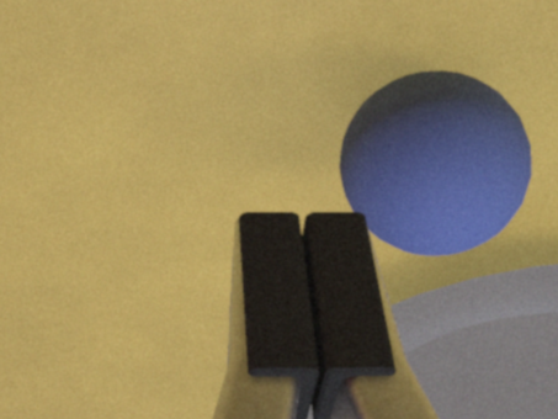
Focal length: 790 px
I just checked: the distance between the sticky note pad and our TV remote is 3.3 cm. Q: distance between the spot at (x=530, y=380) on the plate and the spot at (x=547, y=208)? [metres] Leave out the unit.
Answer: 0.132
